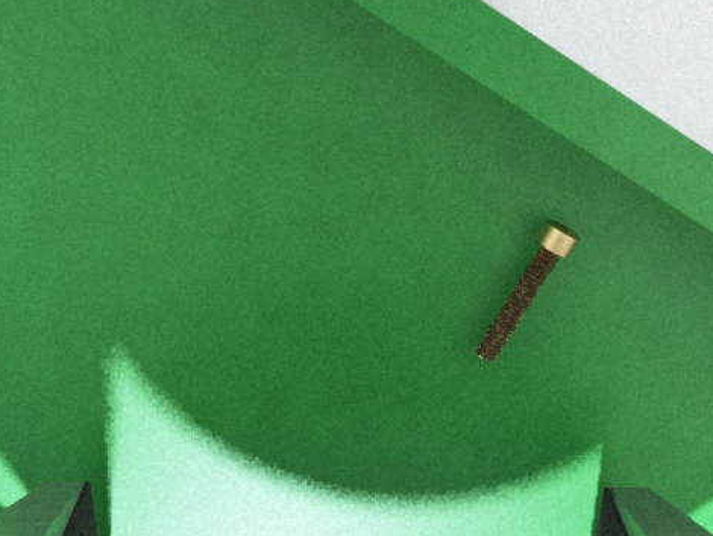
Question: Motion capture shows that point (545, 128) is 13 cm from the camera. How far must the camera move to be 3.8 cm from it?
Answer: 9.2 cm

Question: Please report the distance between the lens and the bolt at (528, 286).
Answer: approx. 13.3 cm

